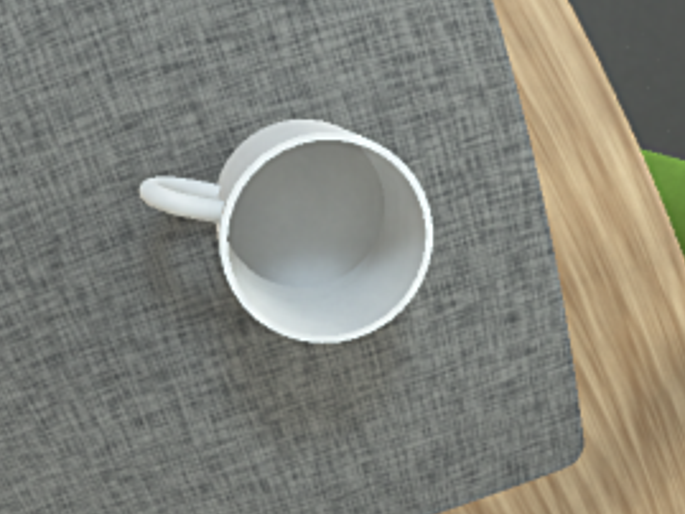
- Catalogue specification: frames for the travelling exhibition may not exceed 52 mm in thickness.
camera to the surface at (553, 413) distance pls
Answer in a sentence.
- In camera coordinates, the surface at (553, 413) has a depth of 471 mm.
